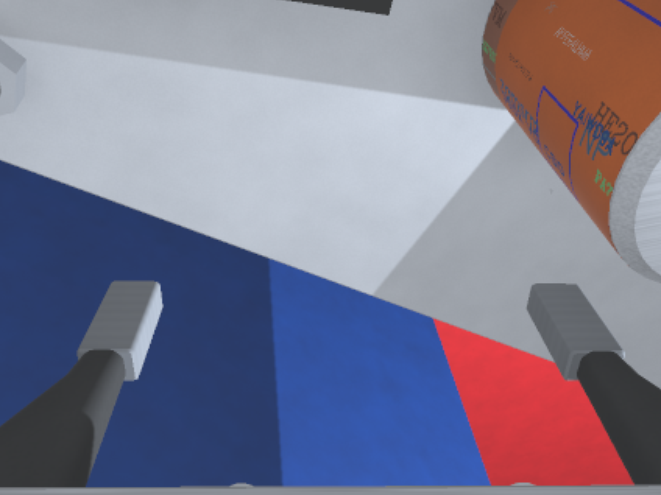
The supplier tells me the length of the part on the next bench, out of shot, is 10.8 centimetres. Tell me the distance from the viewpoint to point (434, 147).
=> roughly 25.9 centimetres
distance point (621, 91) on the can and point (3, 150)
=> roughly 21.8 centimetres
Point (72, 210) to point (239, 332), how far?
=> roughly 24.9 centimetres
